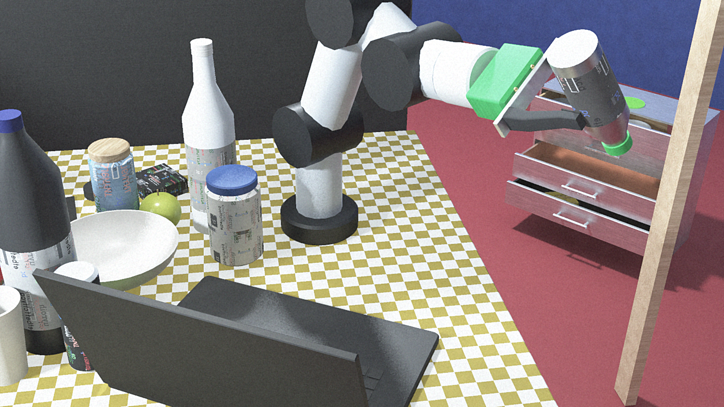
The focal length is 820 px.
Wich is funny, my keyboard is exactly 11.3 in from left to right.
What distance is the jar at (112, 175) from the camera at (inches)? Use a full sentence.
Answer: In camera coordinates, the jar at (112, 175) has a depth of 48 in.
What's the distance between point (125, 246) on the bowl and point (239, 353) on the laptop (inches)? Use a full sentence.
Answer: The 3D distance between point (125, 246) on the bowl and point (239, 353) on the laptop comes to 20.3 in.
